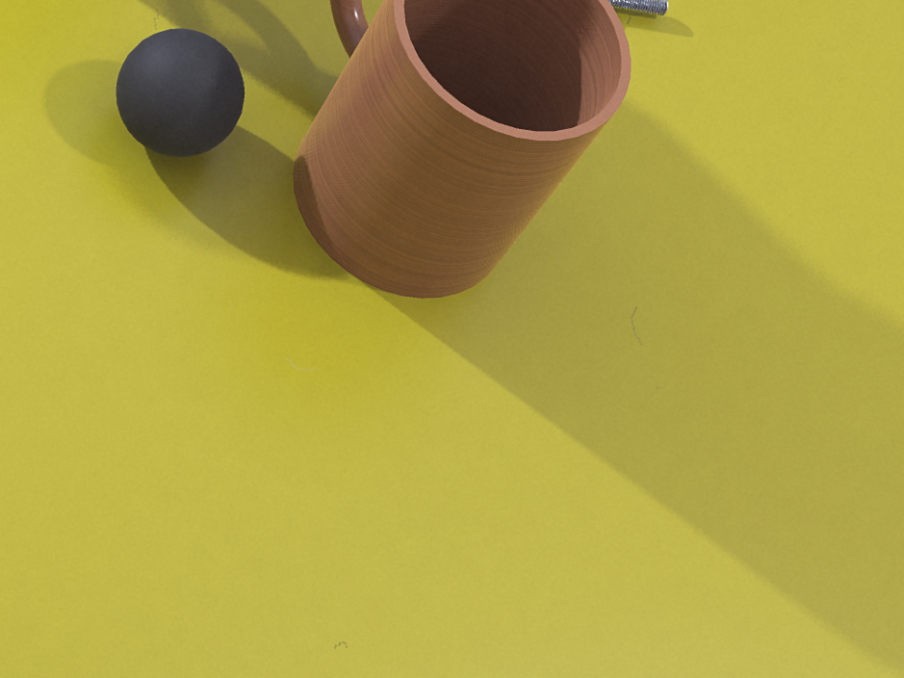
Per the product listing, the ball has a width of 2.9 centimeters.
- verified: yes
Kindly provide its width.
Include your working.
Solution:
Actual size ≈ 2.9 cm (as stated)
There's nothing to calculate: the width is 2.9 cm.
